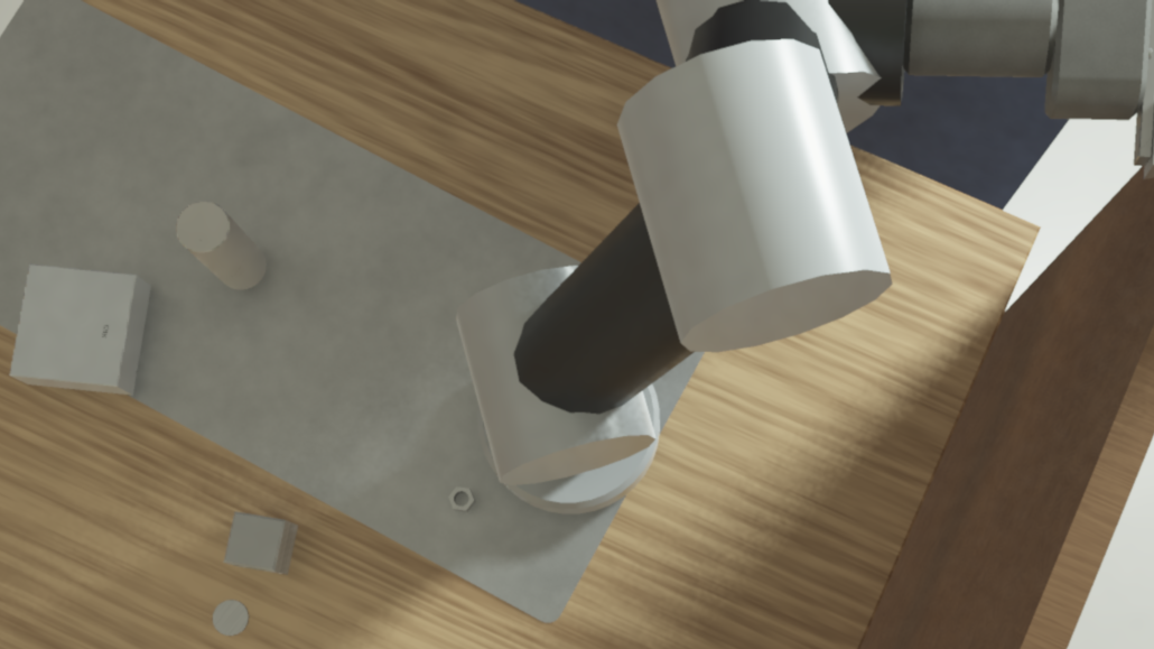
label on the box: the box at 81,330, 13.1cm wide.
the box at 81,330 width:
13.1cm.
